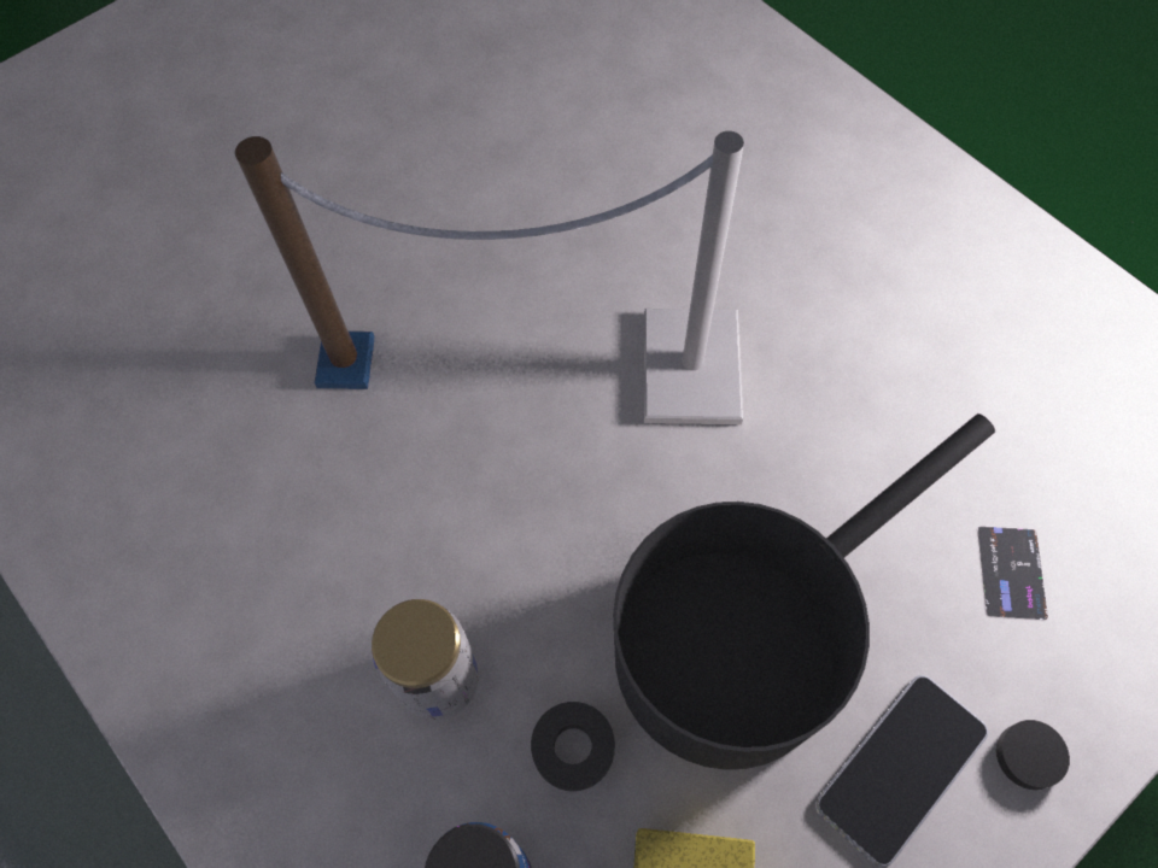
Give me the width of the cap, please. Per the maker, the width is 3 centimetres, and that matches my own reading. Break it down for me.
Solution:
True span = 3.0 cm (as stated)
There's nothing to calculate: the width is 3.0 cm.
